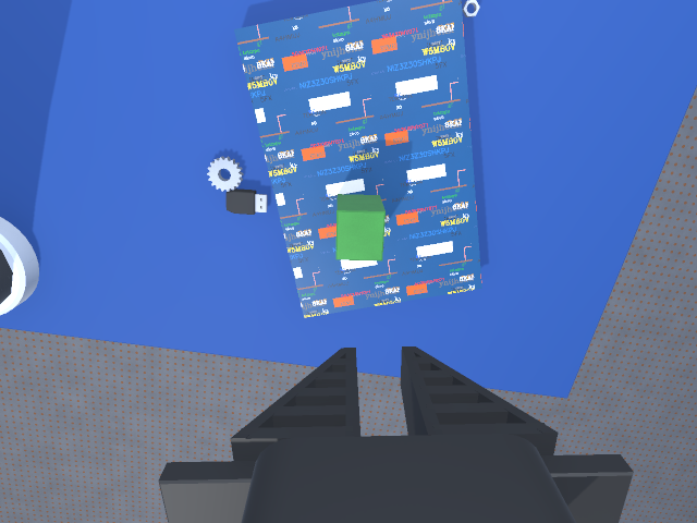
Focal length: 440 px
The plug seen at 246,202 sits 340 millimeters from the camera.
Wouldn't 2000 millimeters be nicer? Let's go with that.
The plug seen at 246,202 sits 340 millimeters from the camera.
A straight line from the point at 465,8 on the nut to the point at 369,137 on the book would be 107 millimeters long.
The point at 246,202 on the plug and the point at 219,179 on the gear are 27 millimeters apart.
